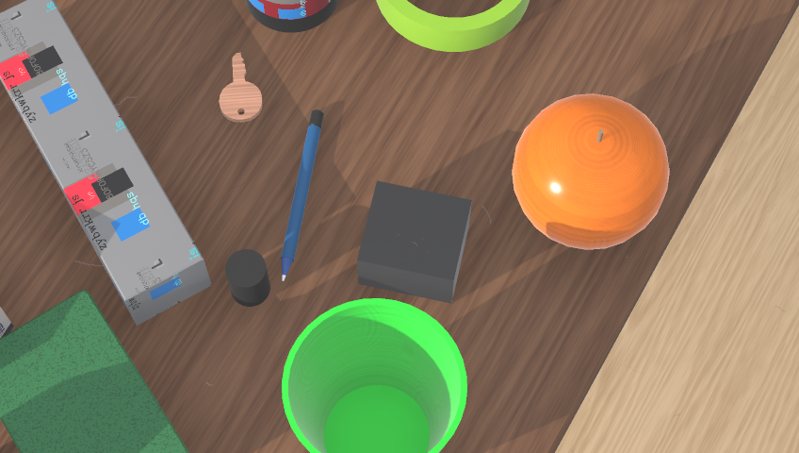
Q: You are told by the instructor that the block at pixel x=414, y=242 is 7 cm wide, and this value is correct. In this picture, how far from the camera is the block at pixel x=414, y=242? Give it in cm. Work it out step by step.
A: Real size ≈ 7.0 cm (your figure)
Endpoints: (364, 231), (462, 252)
Apparent size = √((462 - 364)² + (252 - 231)²) = 100 px
Focal length ≈ 1550 px
Depth = focal length × real size / apparent size = 1550 × 7.0 / 100 = 108.5 cm
